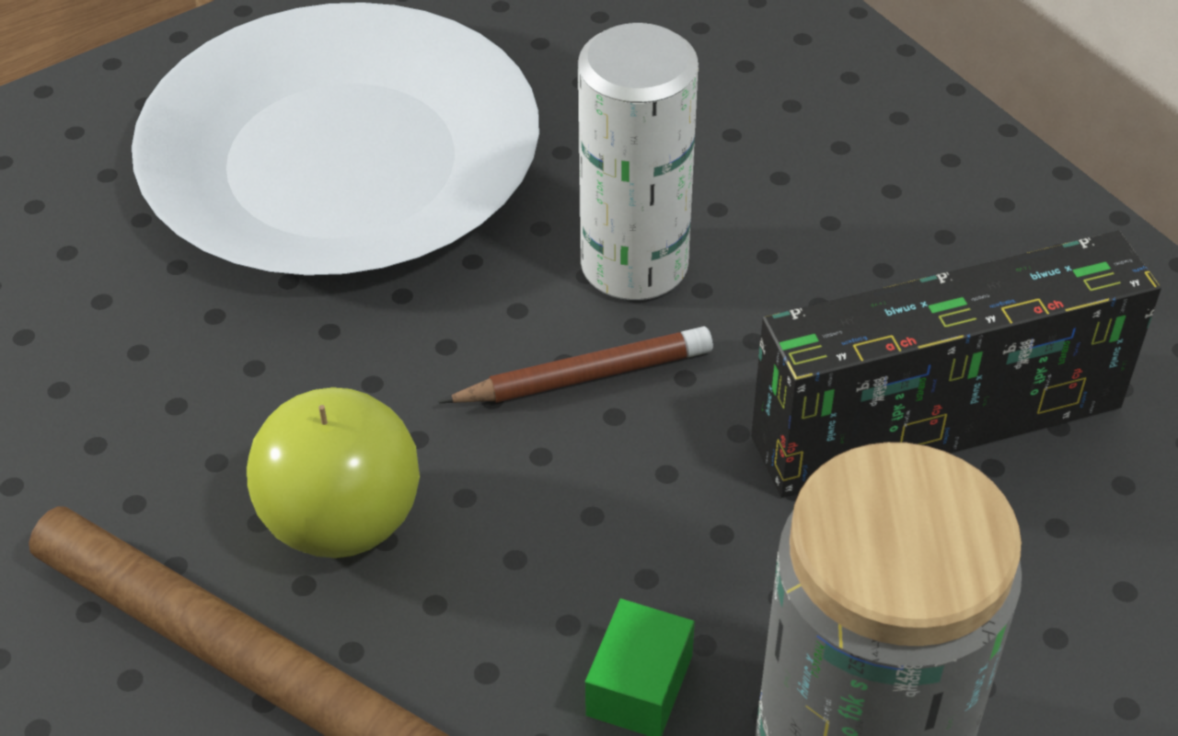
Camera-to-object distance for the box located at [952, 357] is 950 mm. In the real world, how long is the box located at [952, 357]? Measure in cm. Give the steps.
Depth ≈ 95.0 cm (from the question)
Edge pixels: (753, 412), (1152, 312)
Size in the image = √((1152 - 753)² + (412 - 312)²) = 411 px
Focal length ≈ 1820 px
True size = depth × size in the image / focal length = 95.0 × 411 / 1820 = 21.5 cm
